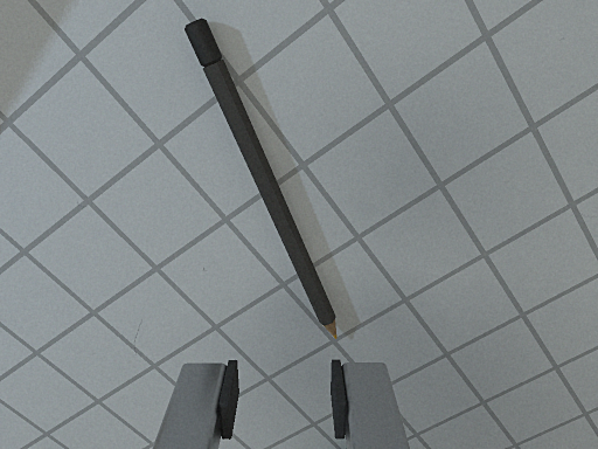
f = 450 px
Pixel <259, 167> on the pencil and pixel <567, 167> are 11.6cm apart.
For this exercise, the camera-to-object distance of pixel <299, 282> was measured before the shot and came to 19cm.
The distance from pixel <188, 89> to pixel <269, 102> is 2.8cm.
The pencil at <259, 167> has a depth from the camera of 16.1cm.
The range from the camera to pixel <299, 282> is 19cm.
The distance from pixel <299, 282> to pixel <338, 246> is 2.3cm.
